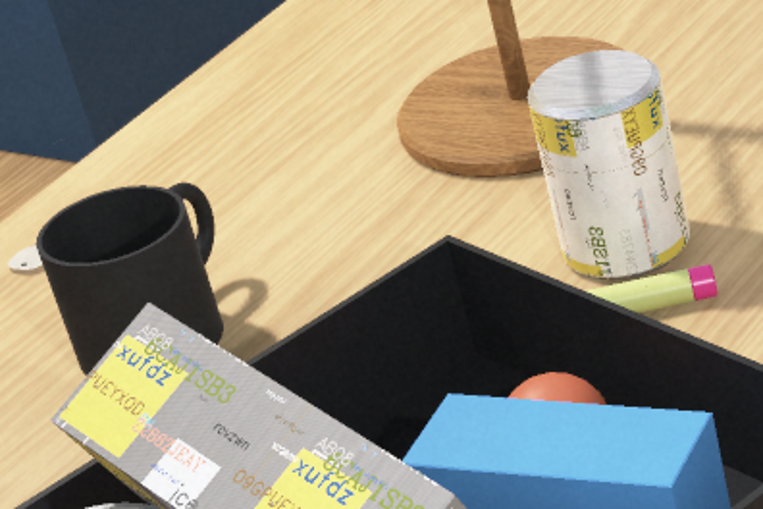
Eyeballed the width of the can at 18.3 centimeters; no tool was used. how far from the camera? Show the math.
Actual size ~ 7.2 cm
Edge pixels: (545, 178), (673, 152)
Size in the image = sqrt((673 - 545)**2 + (178 - 152)**2) = 131 px
Focal length ~ 2550 px
Distance from the camera = focal length * actual size / size in the image = 2550 * 7.2 / 131 = 140.2 cm
